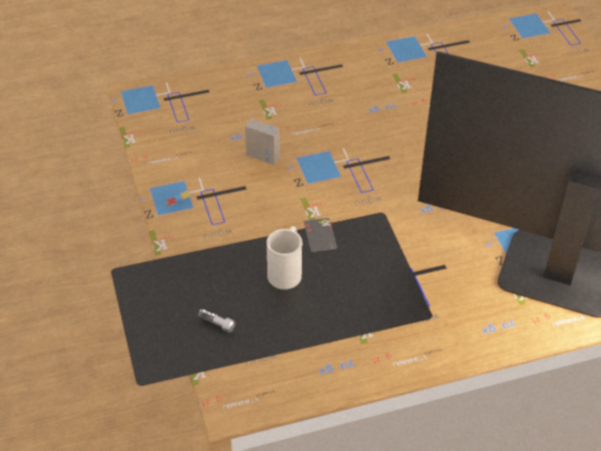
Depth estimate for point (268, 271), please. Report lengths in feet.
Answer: 7.1 ft
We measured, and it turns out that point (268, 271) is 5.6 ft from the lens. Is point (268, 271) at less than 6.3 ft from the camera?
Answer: yes
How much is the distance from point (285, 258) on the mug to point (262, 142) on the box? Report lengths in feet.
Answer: 0.9 ft
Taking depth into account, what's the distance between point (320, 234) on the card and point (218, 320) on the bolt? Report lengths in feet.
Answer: 0.8 ft
